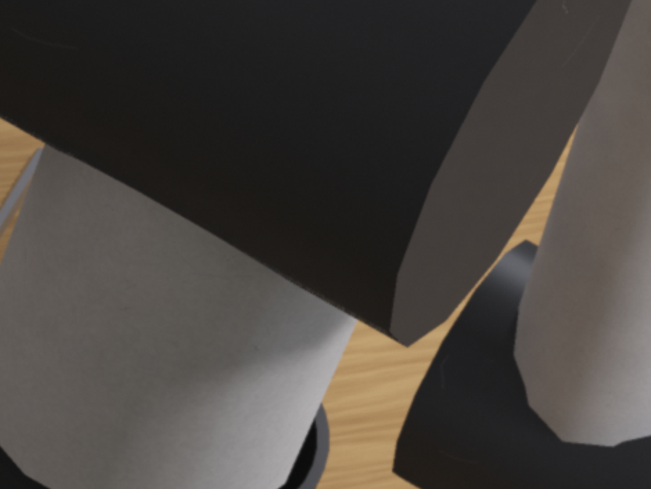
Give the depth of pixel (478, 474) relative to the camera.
About 999mm.
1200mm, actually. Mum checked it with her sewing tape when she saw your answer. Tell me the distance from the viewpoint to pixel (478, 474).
1200mm.
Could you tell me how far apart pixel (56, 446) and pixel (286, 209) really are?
About 76mm.
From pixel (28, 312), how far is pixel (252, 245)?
About 52mm.
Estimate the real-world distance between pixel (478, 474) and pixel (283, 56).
About 555mm.
